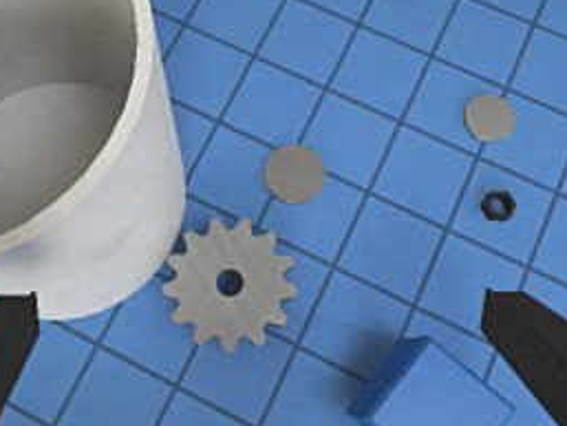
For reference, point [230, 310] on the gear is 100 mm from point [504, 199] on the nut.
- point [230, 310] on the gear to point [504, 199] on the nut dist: 100 mm
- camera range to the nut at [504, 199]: 217 mm
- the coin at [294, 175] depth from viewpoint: 213 mm
